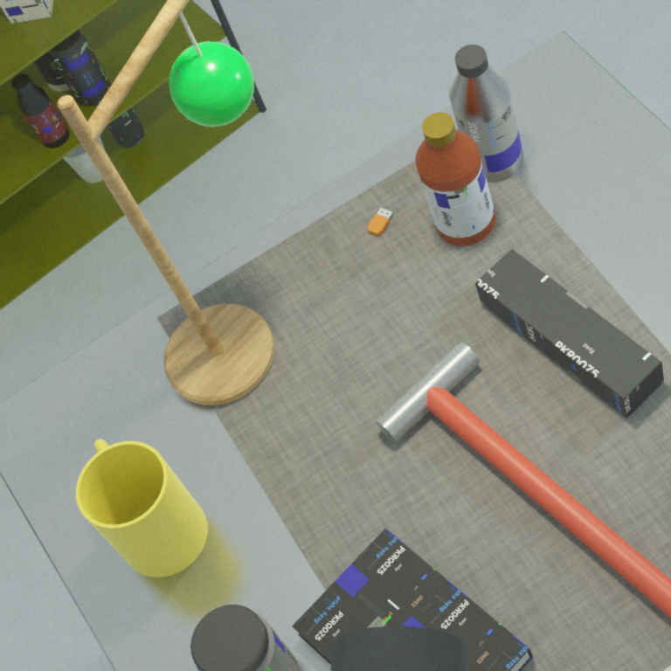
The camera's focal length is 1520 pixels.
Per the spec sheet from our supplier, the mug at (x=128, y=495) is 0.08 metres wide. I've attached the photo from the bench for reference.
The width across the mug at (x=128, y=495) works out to 0.08 metres.
